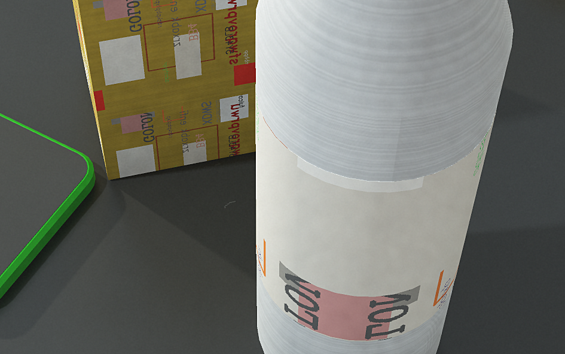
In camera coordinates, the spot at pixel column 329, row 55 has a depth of 25 centimeters.
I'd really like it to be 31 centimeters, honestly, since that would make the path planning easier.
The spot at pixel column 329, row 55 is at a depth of 25 centimeters.
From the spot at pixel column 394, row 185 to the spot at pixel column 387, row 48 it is 4 centimeters.
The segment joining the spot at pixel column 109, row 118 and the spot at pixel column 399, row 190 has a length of 14 centimeters.
